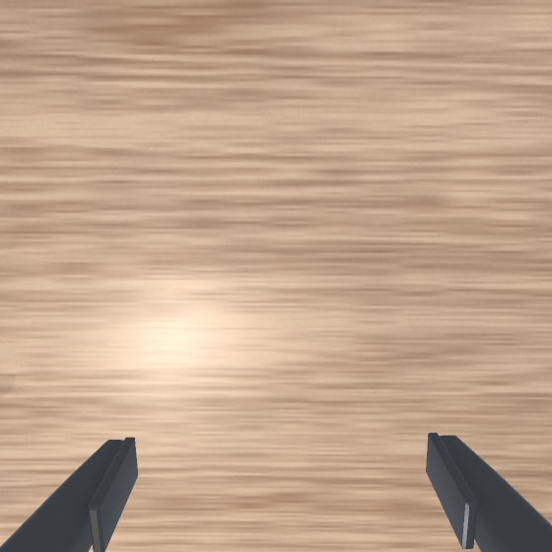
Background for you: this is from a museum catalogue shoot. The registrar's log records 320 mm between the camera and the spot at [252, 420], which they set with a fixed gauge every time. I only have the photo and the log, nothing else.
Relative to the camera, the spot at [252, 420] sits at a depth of 320 mm.
